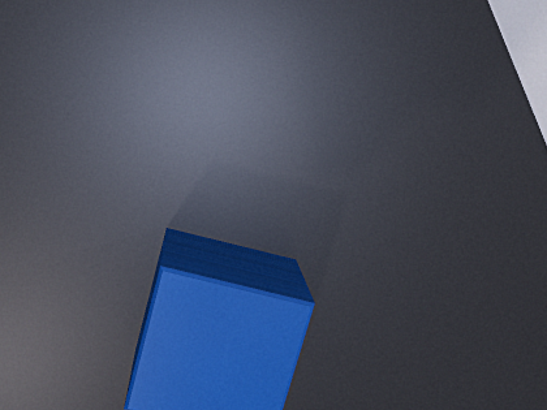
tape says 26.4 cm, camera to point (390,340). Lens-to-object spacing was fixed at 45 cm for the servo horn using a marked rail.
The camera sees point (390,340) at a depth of 26.4 cm.
